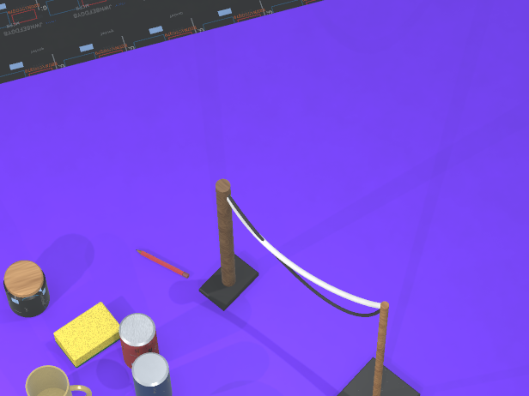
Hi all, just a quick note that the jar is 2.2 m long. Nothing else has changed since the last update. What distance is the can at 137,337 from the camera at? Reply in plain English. It's roughly 3.82 m from the lens.
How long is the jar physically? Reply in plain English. I think there's been a mix-up: it looks like 0.11 m, not 2.2 m.
